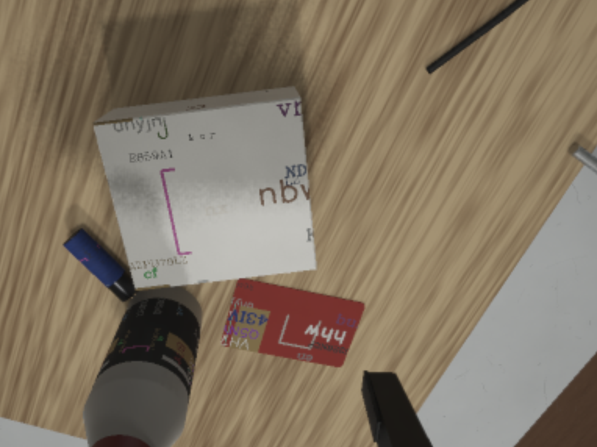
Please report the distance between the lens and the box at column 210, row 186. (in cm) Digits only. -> 21.9
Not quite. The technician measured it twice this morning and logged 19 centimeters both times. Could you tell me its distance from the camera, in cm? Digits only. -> 19
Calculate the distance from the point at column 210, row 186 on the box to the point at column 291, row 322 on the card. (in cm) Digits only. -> 10.8
